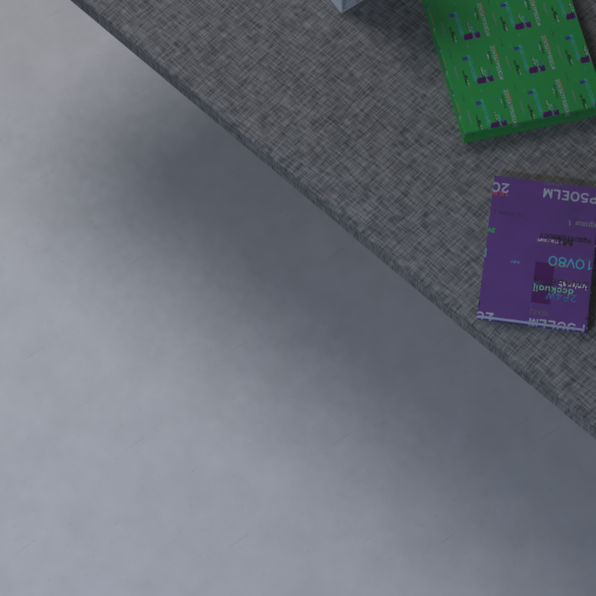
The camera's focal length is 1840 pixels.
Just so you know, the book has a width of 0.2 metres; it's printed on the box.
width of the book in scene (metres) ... 0.2
